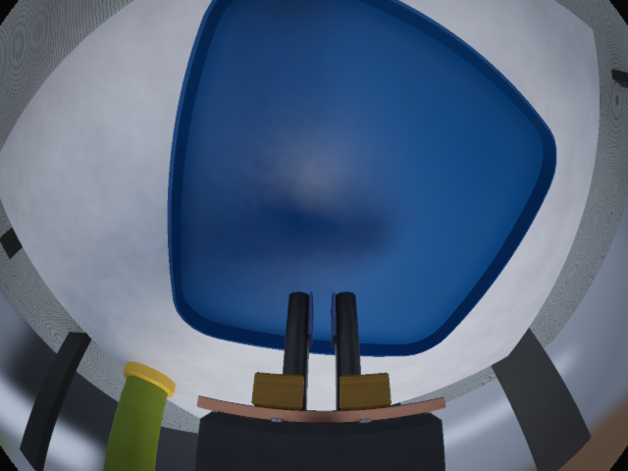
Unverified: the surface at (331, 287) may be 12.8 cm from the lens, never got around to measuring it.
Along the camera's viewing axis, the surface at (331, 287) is 17.3 cm out.
